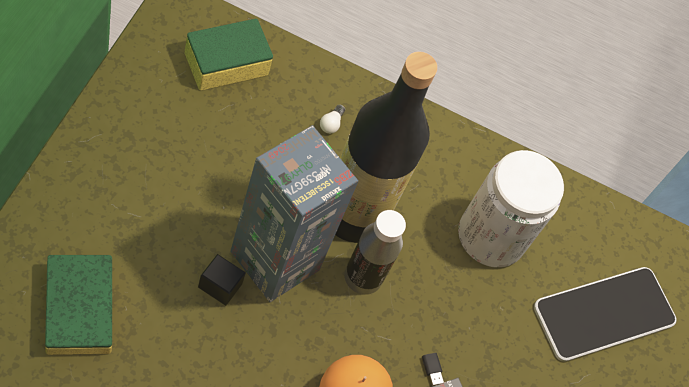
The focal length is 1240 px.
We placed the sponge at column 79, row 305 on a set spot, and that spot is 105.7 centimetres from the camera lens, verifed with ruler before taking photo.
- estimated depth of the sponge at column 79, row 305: 105.7 centimetres.
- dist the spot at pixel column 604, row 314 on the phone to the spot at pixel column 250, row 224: 35.5 centimetres.
